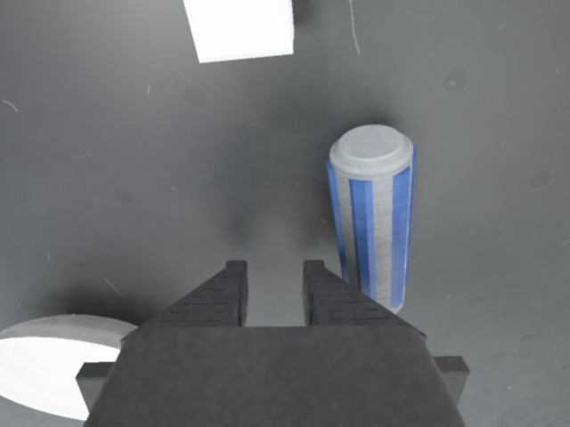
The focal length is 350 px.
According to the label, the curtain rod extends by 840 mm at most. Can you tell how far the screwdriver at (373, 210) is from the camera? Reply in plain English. The z-distance from the camera to the screwdriver at (373, 210) is 100 mm.
